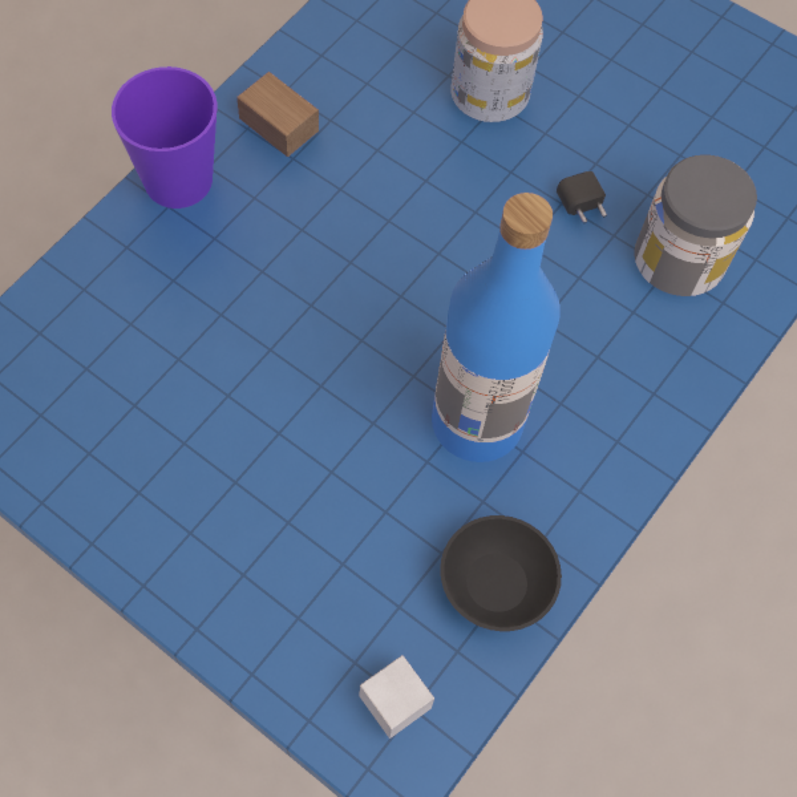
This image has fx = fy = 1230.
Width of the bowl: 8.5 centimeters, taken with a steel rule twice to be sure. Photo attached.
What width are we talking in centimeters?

The bowl measures 8.5 centimetres across.

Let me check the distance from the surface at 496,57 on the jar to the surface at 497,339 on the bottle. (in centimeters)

The vector from the surface at 496,57 on the jar to the surface at 497,339 on the bottle has a length of 33.5 centimetres.

